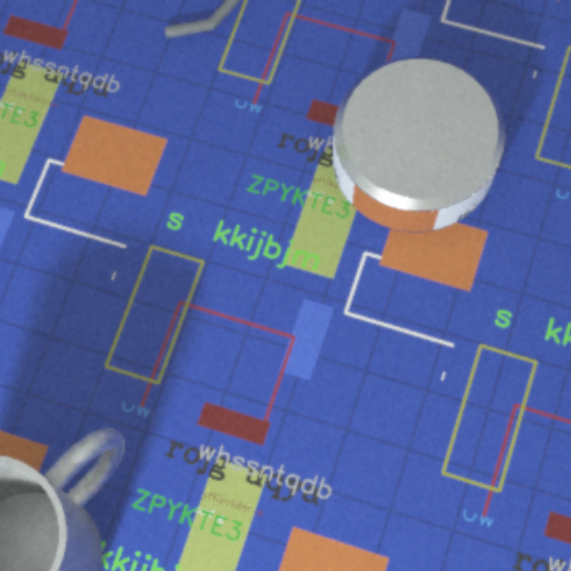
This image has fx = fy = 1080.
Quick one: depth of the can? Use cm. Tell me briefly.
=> About 53.3 centimeters.
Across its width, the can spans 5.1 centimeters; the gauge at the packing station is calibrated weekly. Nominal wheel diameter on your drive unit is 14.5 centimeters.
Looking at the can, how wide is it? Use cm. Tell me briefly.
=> 5.1 centimeters wide.
